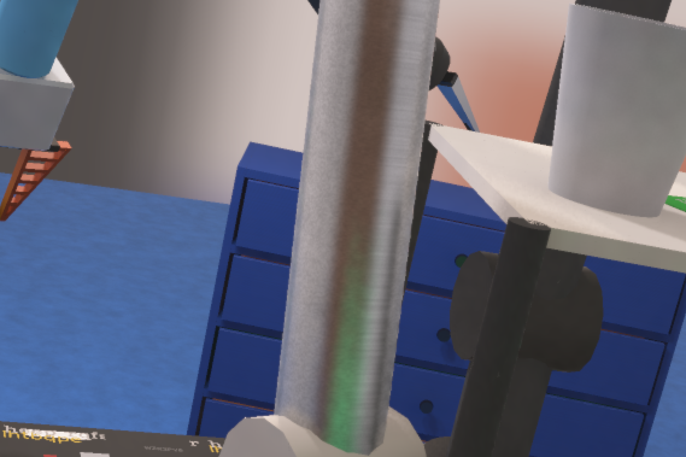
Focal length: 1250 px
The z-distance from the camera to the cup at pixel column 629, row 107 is 63 cm.
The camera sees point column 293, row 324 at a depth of 58.4 cm.
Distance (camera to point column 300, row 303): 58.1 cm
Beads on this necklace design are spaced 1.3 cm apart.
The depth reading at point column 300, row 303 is 58.1 cm.
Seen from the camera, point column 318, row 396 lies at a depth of 57.8 cm.
